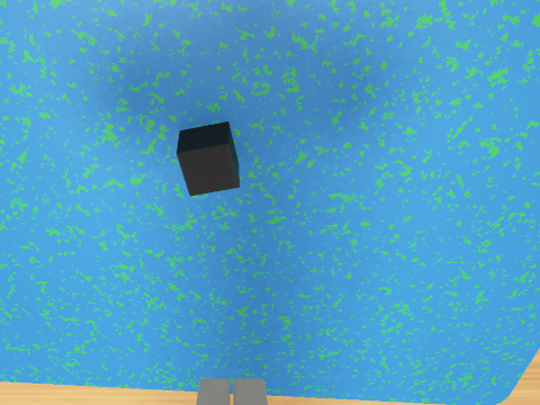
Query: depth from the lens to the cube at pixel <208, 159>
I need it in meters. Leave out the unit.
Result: 0.222
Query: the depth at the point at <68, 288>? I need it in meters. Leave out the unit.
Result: 0.288
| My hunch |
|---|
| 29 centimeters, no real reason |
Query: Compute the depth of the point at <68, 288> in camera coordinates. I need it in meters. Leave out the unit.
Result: 0.288
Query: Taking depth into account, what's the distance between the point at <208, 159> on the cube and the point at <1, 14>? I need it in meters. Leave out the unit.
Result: 0.096
